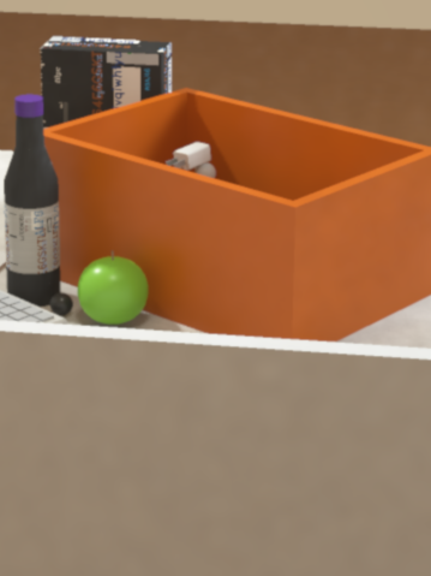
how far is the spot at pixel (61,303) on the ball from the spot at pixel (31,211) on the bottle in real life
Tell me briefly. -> It's about 0.11 m.
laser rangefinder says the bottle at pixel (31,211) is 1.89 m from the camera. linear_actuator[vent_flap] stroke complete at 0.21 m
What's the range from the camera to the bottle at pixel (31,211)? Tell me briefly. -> I'll go with the given 1.89 m.
